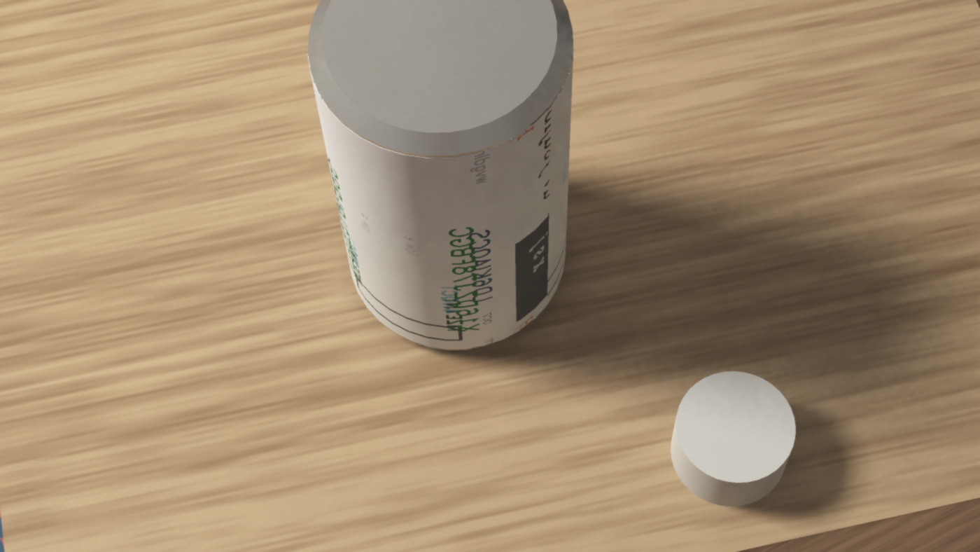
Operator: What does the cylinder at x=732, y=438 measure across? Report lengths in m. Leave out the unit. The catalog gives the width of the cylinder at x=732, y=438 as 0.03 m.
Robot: 0.03
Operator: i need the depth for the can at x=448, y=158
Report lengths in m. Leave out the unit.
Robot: 0.39
